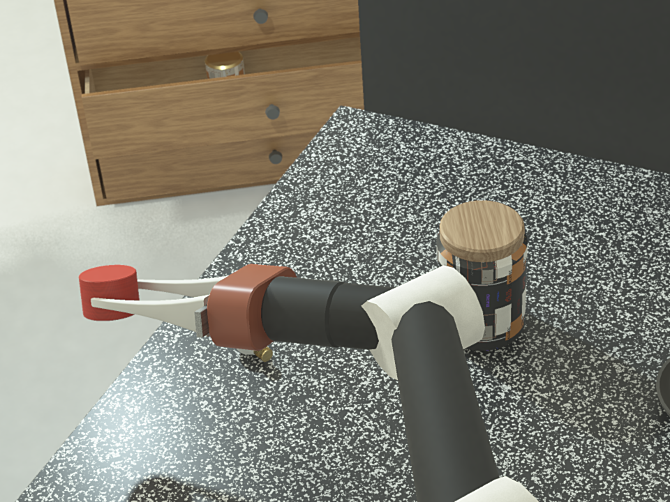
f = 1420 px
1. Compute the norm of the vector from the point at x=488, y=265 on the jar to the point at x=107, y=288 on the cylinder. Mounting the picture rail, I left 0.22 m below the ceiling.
0.34 m
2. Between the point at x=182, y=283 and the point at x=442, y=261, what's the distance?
0.24 m
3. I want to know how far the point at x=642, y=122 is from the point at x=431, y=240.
0.33 m
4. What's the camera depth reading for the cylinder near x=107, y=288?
1.23 m
